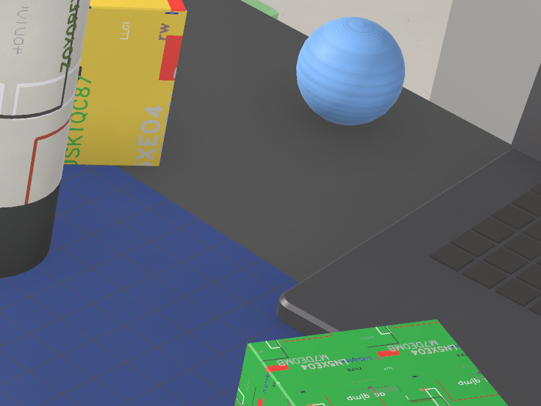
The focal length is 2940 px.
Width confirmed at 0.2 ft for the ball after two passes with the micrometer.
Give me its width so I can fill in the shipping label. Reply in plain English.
The true width of the ball is 0.2 ft.
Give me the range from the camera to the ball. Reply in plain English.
The depth at the ball is 5.4 ft.
